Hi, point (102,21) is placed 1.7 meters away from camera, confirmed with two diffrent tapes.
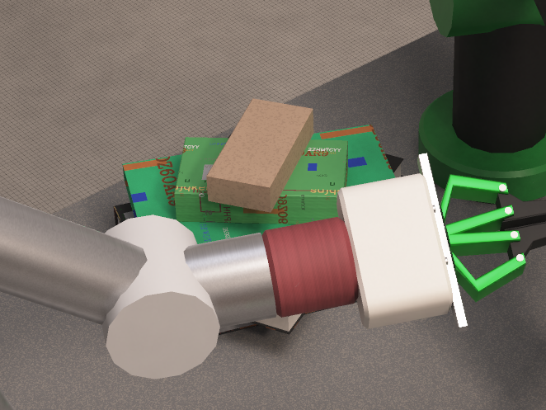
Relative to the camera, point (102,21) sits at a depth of 1.7 meters.
